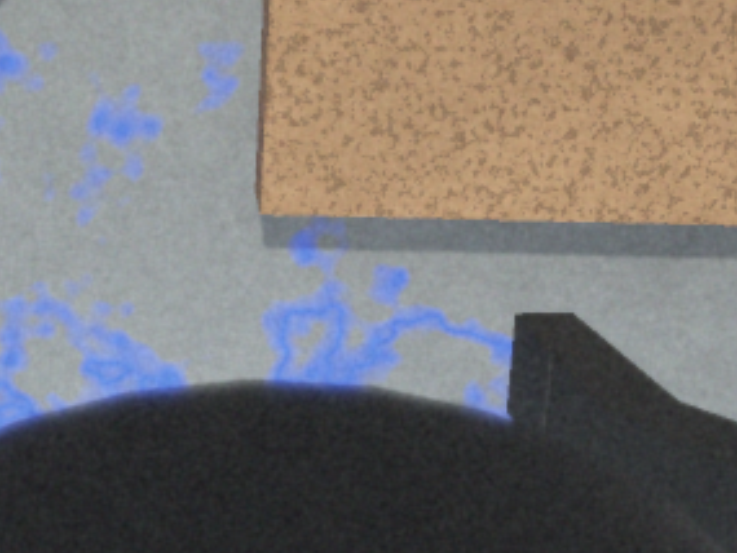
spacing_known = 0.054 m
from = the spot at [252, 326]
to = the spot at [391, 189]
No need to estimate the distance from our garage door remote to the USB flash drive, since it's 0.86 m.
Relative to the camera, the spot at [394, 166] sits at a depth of 0.186 m.
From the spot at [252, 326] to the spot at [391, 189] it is 0.054 m.
